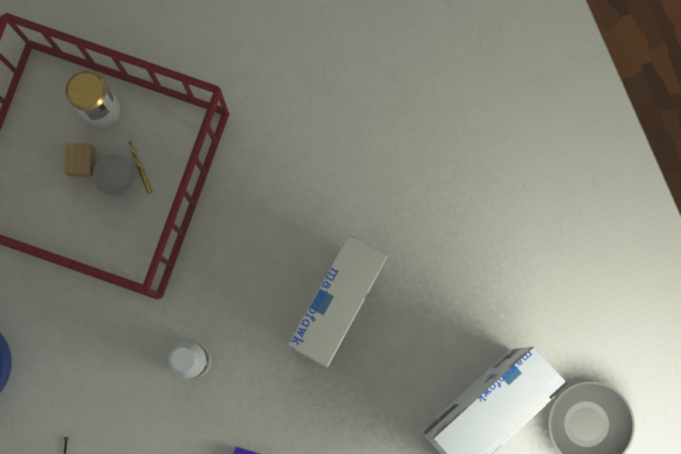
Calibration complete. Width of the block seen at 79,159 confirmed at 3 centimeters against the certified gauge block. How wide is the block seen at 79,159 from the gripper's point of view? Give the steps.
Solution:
Real span ~ 3.0 cm (as stated)
No estimate is needed, so the answer is 3.0 cm.
